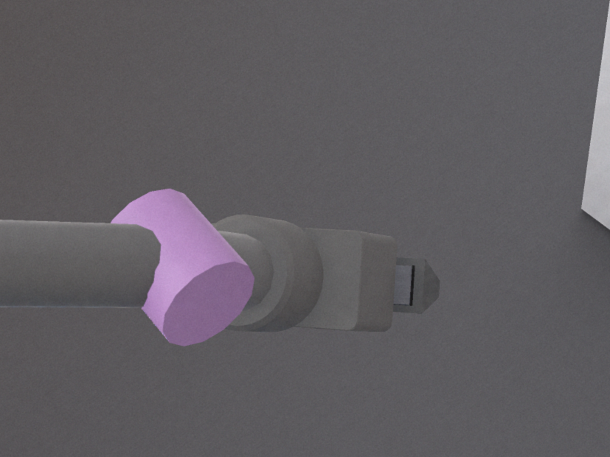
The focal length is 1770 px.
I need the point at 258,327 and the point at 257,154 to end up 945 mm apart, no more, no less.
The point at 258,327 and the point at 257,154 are 1497 mm apart.
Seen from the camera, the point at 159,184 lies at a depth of 2410 mm.
